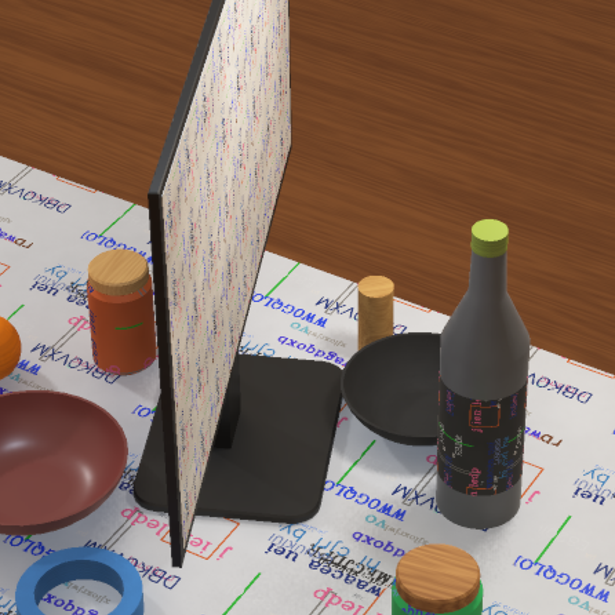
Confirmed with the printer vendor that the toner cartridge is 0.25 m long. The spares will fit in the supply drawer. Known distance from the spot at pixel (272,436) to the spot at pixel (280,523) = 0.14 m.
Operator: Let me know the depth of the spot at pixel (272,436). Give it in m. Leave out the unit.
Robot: 2.95
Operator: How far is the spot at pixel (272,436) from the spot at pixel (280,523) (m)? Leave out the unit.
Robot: 0.14
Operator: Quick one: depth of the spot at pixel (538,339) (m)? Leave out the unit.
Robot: 4.72
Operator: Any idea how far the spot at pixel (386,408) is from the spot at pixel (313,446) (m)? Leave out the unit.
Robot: 0.12
